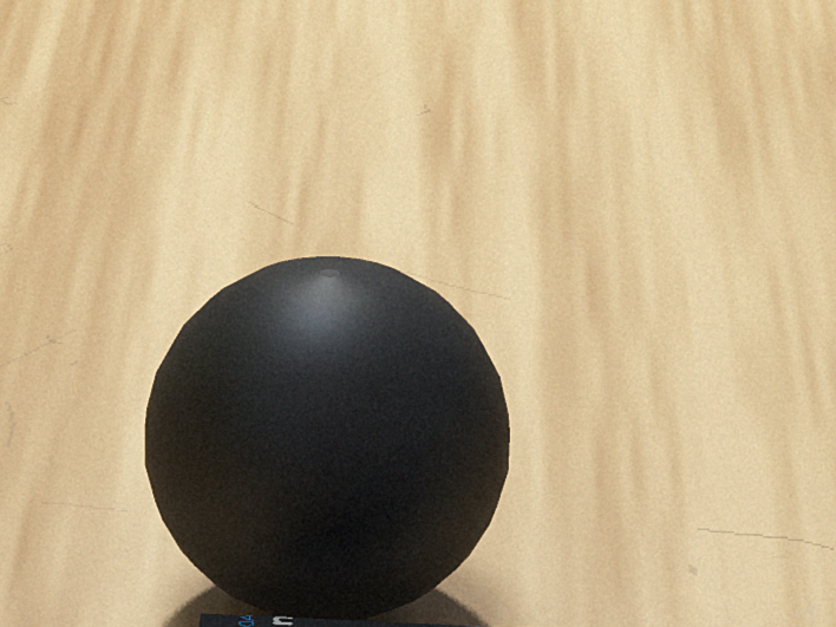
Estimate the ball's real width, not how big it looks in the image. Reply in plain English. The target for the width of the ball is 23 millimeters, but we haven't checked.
42 millimeters, roughly.
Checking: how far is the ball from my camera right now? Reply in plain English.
The camera is 453 millimeters from the ball.
